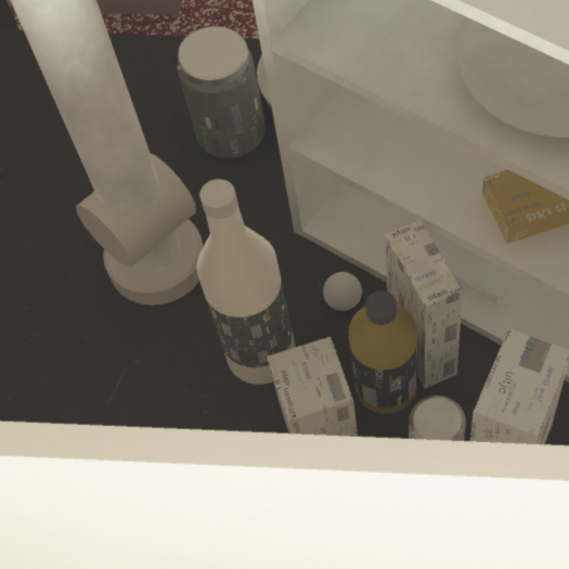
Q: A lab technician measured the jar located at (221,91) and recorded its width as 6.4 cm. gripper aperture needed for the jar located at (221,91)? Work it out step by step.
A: Physical size ≈ 6.4 cm (as stated)
Answer: 6.4 cm
